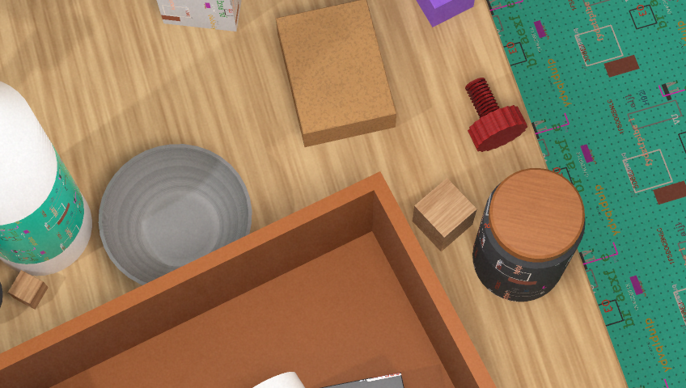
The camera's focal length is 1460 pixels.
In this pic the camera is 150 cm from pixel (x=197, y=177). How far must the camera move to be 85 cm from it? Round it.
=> 65 cm.
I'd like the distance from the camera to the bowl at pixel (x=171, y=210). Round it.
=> 150 cm.
